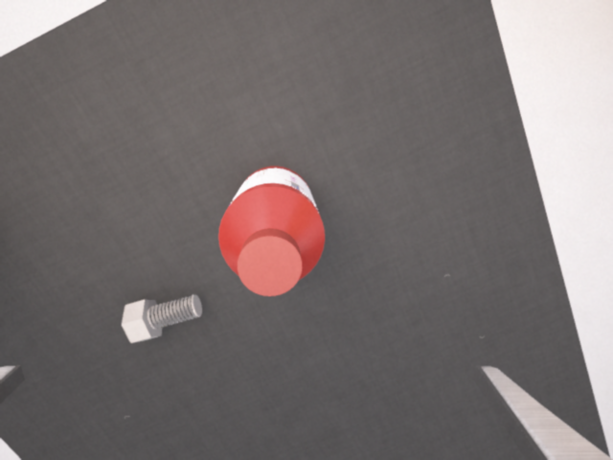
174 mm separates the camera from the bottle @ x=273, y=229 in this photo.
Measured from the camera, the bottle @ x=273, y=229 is 174 mm away.
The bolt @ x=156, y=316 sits 296 mm from the camera.
